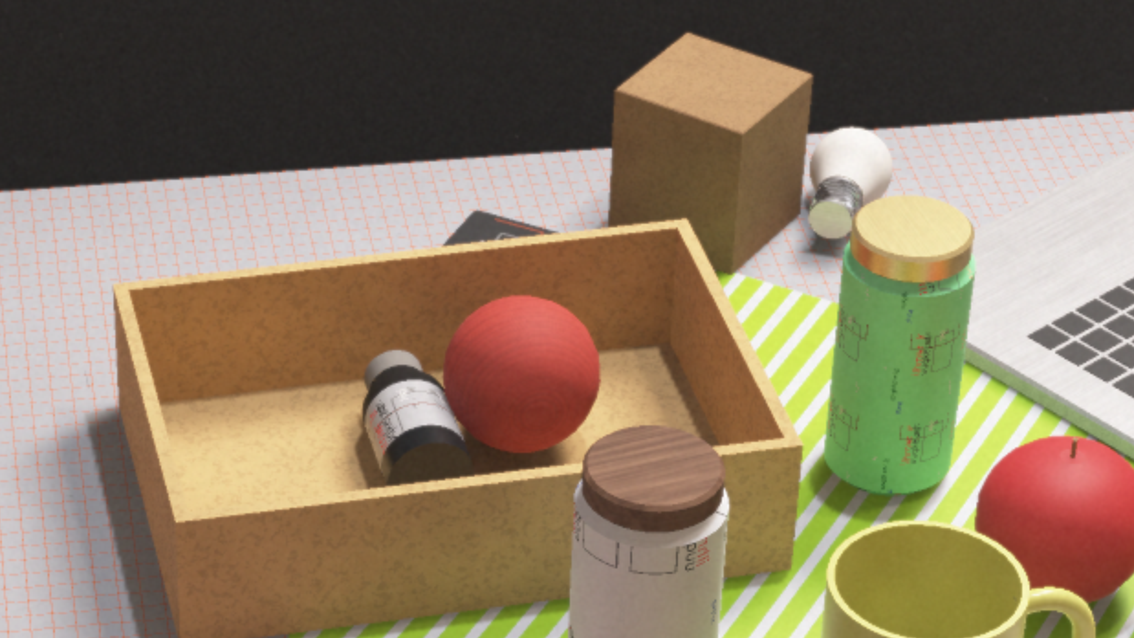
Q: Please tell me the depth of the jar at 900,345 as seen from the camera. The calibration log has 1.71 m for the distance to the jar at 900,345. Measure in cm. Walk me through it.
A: Distance ≈ 171.0 cm (from the question)
No estimate is needed, so the answer is 171.0 cm.
